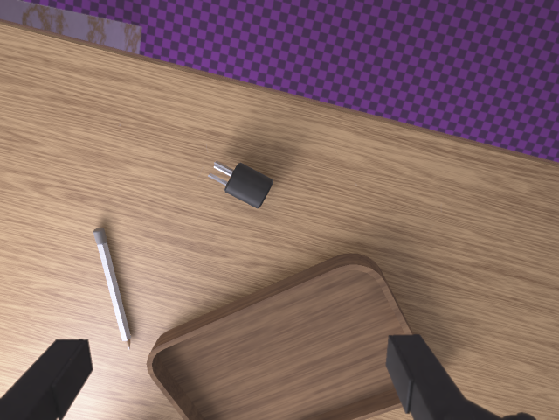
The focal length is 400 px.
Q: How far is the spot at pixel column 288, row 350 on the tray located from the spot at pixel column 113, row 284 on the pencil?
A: 194 mm.
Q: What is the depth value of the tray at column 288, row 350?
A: 428 mm.
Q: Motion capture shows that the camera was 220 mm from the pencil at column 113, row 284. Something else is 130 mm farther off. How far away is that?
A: 350 mm.
